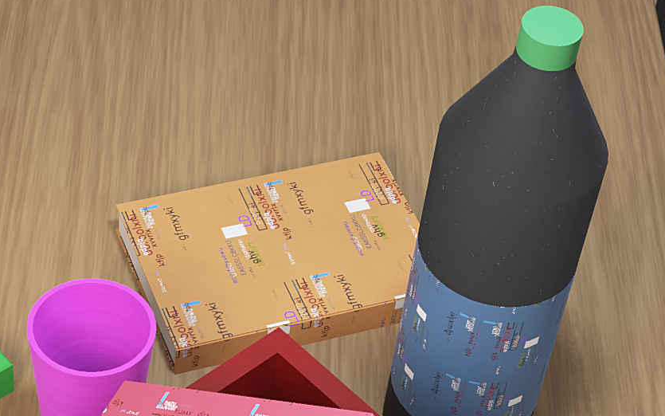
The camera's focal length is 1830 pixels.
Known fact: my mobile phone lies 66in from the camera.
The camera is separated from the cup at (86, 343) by 41in.
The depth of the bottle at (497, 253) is 37in.
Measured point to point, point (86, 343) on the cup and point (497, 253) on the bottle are 10in apart.
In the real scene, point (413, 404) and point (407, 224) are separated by 7in, point to point.
